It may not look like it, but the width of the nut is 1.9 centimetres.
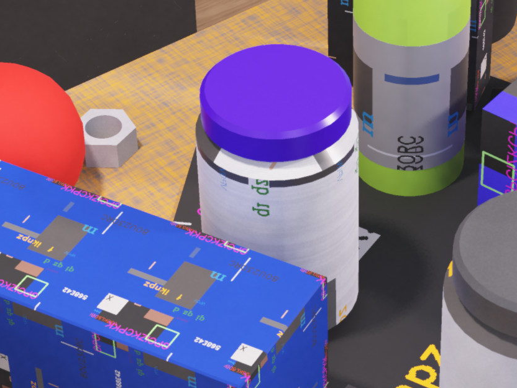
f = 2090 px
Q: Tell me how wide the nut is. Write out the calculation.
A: Real span ≈ 1.9 cm, as given
No estimate is needed, so the answer is 1.9 cm.
